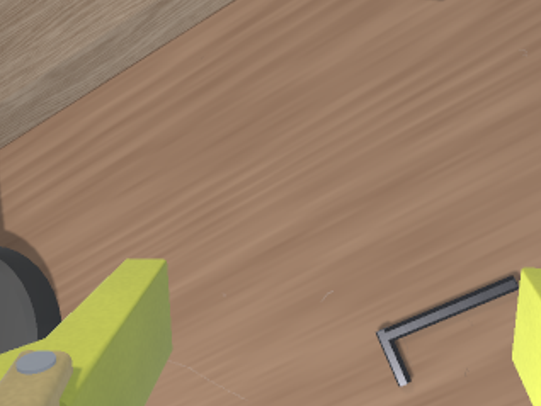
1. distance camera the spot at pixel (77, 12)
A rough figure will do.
56 inches.
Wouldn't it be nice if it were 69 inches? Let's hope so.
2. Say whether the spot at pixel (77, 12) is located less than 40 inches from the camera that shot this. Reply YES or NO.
NO.
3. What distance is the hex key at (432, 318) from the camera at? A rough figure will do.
10 inches.
